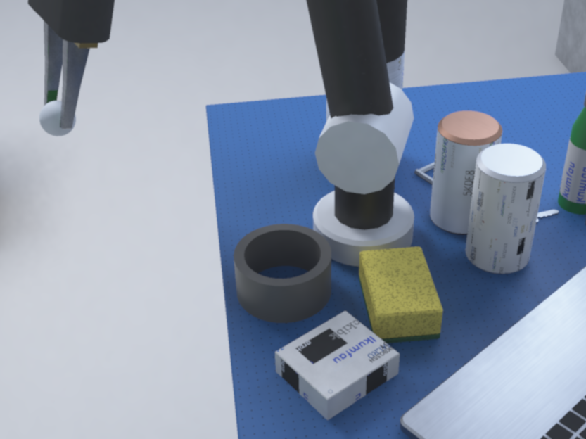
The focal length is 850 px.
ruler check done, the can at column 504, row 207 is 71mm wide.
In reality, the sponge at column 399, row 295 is 77mm wide.
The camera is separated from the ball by 1039mm.
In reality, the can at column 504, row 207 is 71mm wide.
